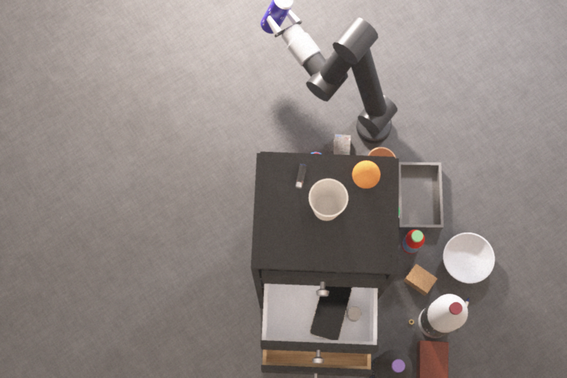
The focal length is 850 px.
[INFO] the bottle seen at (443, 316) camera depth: 2.1 m
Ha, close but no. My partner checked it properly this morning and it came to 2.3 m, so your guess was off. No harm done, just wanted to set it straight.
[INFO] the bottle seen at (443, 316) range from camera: 2.3 m
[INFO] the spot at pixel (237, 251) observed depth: 2.6 m
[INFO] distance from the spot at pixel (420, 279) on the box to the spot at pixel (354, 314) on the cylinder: 0.5 m
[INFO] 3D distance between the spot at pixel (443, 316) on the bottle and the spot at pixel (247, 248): 0.7 m
